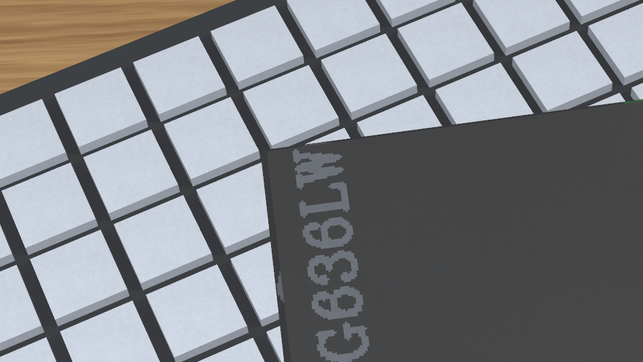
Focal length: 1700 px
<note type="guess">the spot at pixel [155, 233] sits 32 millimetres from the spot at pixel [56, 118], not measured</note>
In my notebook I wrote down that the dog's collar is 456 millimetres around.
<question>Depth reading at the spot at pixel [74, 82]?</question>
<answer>384 millimetres</answer>
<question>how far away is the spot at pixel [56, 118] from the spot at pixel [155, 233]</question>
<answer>41 millimetres</answer>
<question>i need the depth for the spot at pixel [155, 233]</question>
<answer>358 millimetres</answer>
